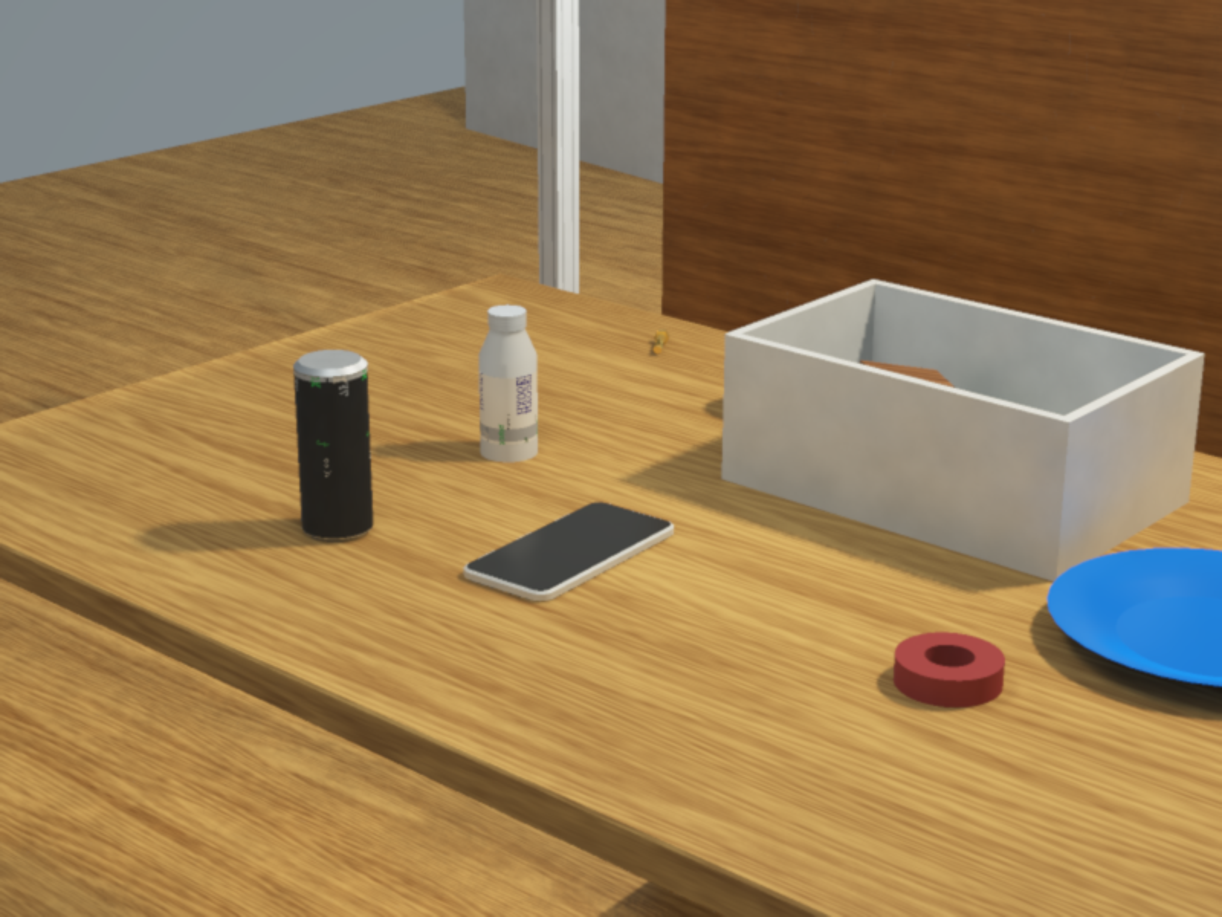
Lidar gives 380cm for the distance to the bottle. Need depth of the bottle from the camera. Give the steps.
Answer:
Depth = 380.0 cm, as given
Answer: 380.0 cm
